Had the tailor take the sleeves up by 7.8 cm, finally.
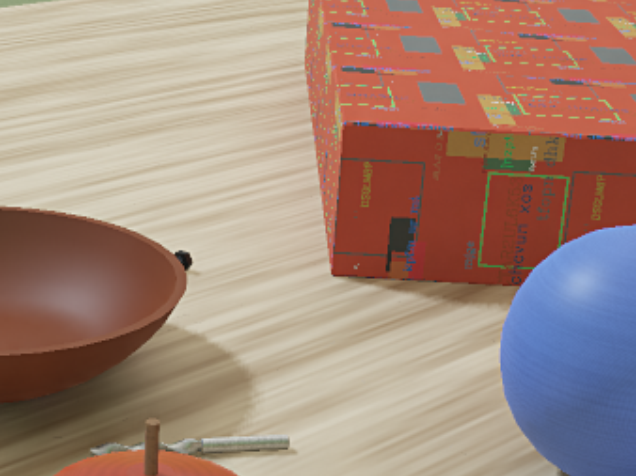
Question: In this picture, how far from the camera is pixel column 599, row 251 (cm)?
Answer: 40.1 cm

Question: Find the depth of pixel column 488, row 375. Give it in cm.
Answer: 48.4 cm

